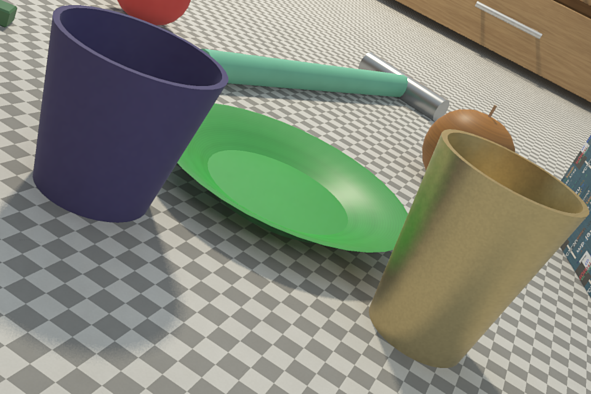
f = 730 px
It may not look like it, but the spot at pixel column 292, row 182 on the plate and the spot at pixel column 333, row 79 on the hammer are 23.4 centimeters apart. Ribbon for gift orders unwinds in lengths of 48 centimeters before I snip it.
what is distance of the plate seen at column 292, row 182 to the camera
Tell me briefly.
43.6 centimeters.

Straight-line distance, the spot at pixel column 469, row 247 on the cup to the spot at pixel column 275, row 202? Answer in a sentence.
I get 13.3 centimeters.

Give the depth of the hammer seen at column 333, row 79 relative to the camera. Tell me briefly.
Depth: 64.7 centimeters.

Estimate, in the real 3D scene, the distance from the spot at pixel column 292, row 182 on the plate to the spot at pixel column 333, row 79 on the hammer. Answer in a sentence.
That's given as 23.4 centimeters.

